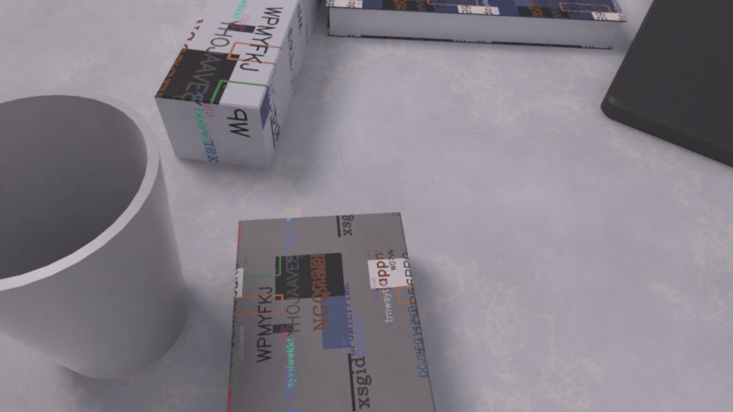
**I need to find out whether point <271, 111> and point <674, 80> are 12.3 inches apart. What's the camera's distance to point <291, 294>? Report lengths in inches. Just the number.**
7

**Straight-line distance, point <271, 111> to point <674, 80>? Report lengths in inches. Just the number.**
8.9

